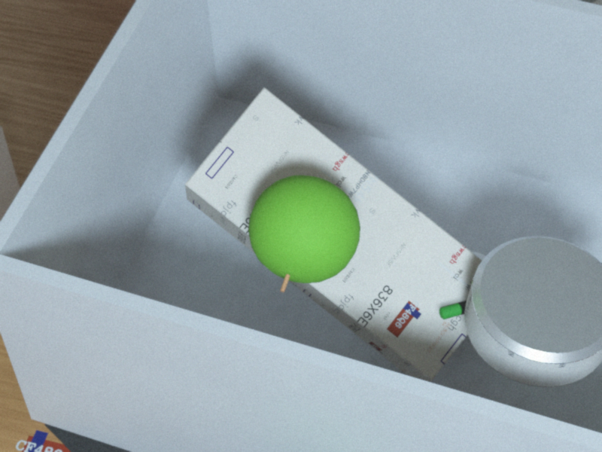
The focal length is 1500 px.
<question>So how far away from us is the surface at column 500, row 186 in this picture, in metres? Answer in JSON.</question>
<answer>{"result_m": 1.049}</answer>
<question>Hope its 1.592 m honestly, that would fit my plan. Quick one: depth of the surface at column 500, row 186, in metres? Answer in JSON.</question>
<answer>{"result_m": 1.049}</answer>
